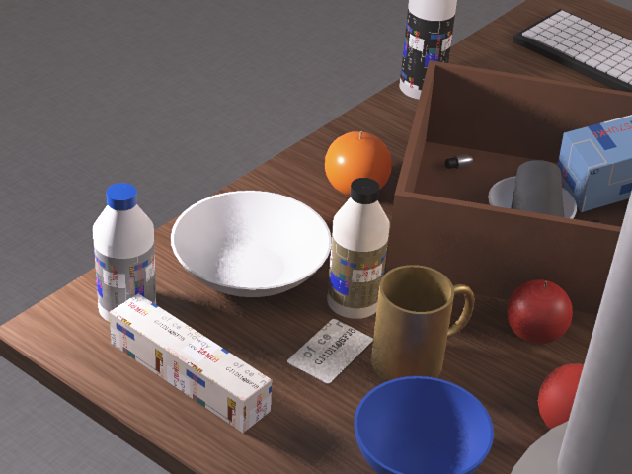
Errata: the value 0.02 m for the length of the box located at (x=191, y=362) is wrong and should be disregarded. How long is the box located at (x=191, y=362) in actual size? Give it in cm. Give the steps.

Depth ≈ 123.7 cm
Edge pixels: (114, 309), (267, 413)
Span in pixels = √((267 − 114)² + (413 − 309)²) = 185 px
Focal length ≈ 1240 px
Real span = depth × span in pixels ÷ focal length = 123.7 × 185 ÷ 1240 = 18.5 cm
